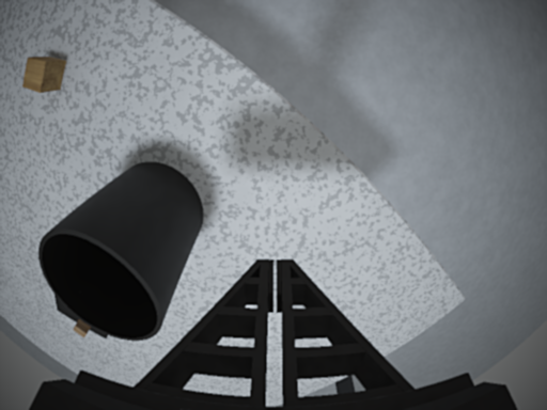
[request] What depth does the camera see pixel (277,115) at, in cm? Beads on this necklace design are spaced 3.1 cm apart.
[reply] 17.7 cm.
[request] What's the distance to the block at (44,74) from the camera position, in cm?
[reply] 12.6 cm.
